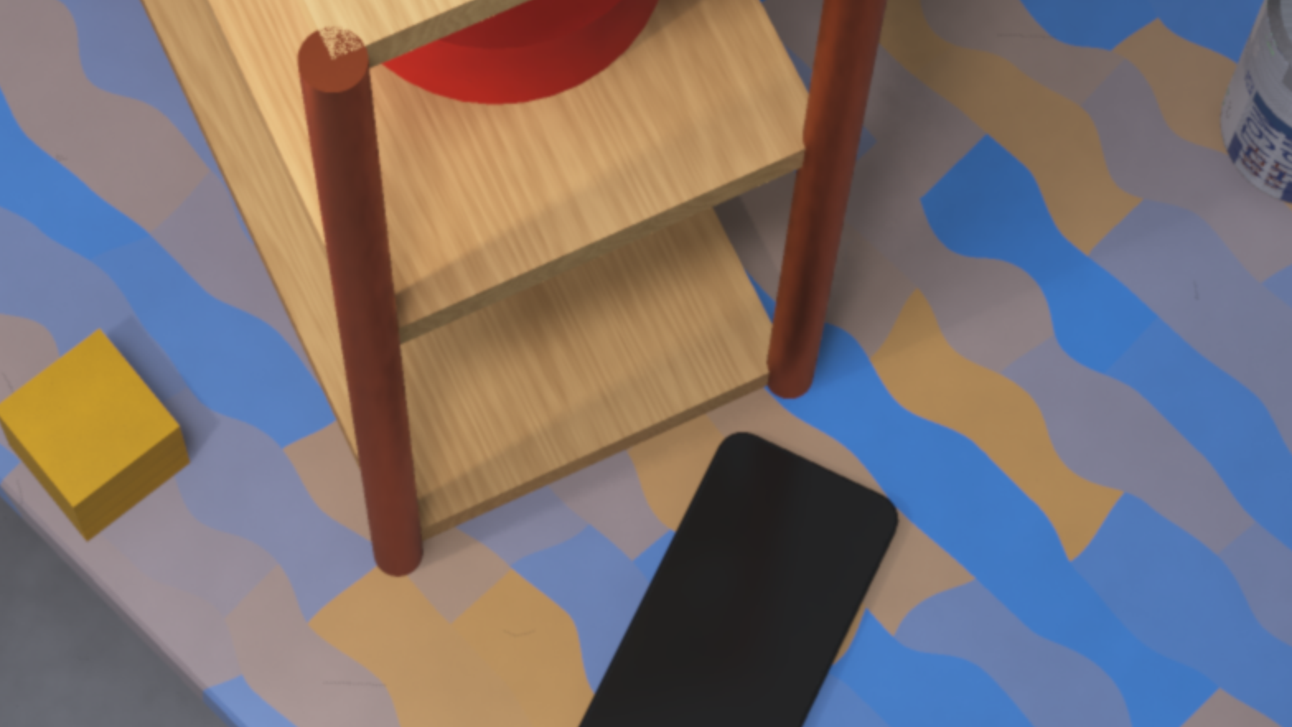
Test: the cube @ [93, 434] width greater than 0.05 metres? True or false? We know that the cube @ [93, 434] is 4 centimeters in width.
False.
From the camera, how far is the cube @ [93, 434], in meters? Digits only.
1.18
